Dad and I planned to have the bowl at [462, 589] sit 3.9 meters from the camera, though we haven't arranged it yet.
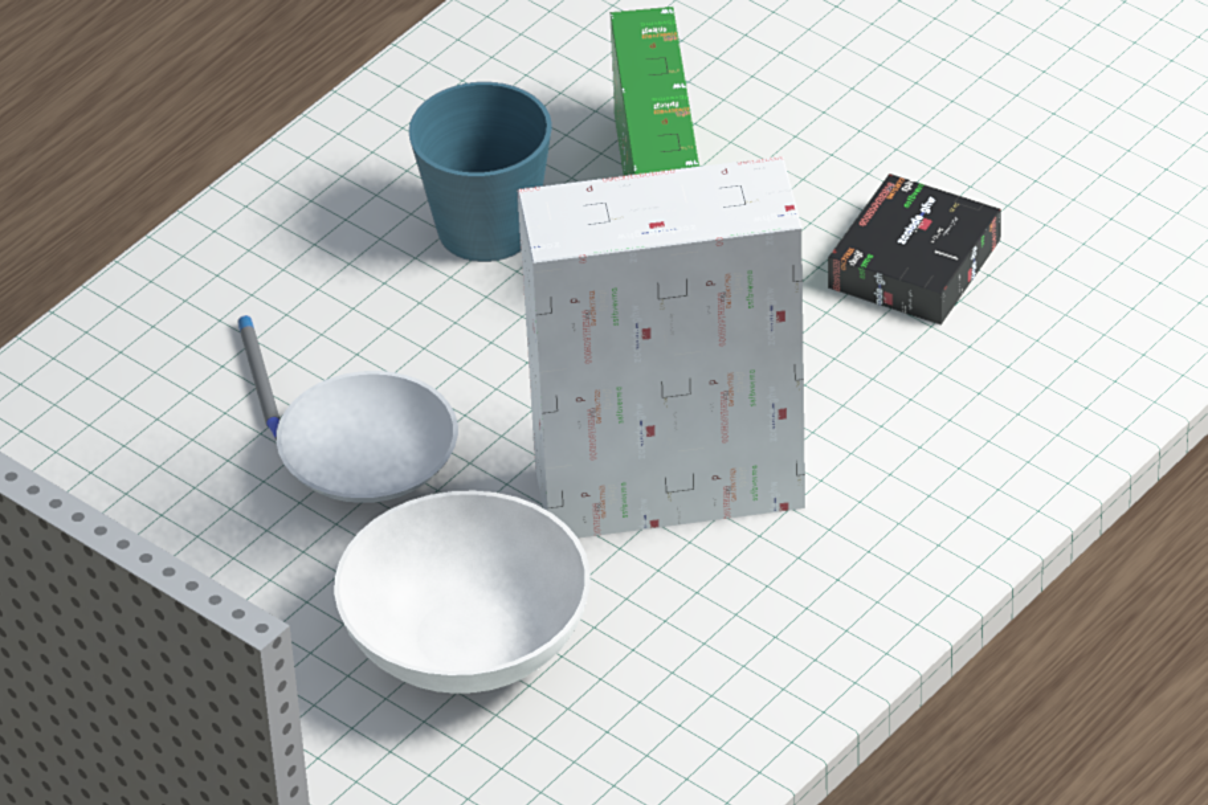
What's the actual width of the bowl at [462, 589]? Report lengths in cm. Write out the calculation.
Distance from the camera ≈ 305.2 cm
Edge pixels: (335, 592), (587, 592)
Size in pixels = 587 − 335 = 252 px
Focal length ≈ 5340 px
Physical size = distance from the camera × size in pixels ÷ focal length = 305.2 × 252 ÷ 5340 = 14.4 cm
